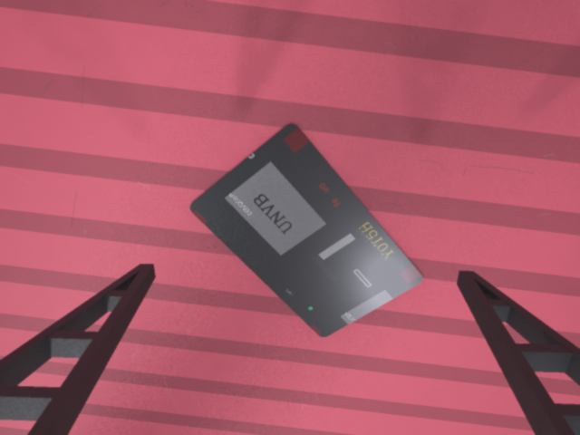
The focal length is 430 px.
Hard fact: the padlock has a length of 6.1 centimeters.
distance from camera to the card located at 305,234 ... 17.1 centimeters.
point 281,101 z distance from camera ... 14.8 centimeters.
